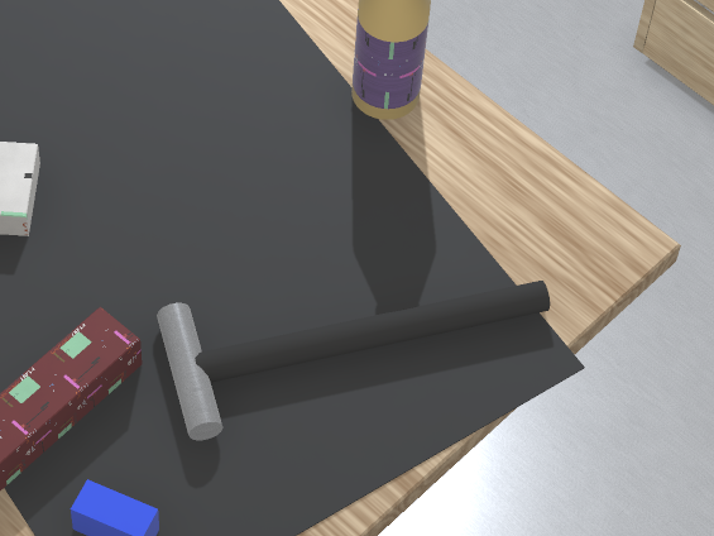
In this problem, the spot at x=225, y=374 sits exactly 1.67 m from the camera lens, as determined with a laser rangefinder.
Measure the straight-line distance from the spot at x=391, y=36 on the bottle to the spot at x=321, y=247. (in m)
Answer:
0.18
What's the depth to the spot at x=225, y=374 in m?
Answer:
1.67
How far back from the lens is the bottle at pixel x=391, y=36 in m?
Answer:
1.74
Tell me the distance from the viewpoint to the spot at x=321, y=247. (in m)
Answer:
1.76
